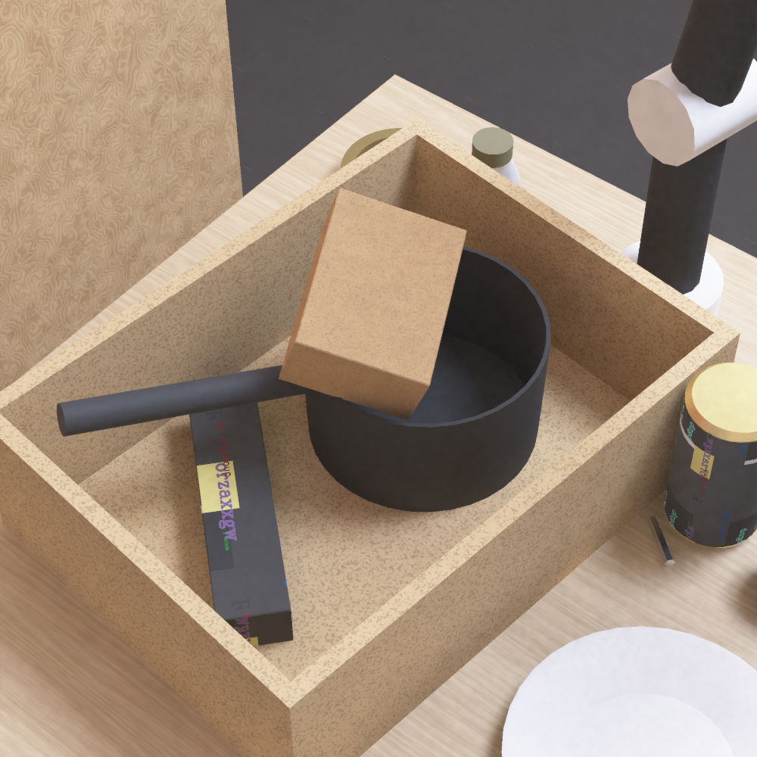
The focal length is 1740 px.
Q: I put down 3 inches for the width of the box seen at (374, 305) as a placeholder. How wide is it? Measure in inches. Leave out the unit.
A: 3.6
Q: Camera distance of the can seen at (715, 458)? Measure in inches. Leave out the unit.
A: 43.4
